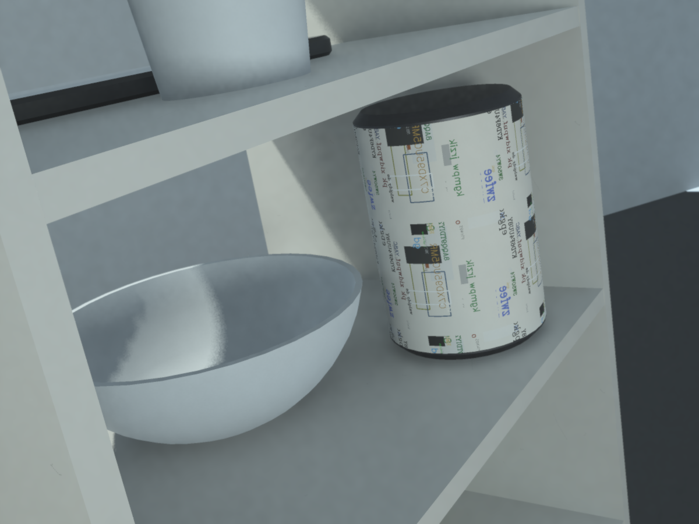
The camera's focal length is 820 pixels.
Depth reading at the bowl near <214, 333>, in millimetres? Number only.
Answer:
401
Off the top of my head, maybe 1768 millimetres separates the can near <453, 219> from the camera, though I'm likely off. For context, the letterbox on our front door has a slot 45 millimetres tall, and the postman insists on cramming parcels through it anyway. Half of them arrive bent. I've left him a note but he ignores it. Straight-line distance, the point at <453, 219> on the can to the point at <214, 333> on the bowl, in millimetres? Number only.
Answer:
137
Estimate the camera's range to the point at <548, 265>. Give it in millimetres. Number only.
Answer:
421
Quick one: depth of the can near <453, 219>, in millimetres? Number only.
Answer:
336
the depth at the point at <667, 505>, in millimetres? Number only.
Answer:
2011
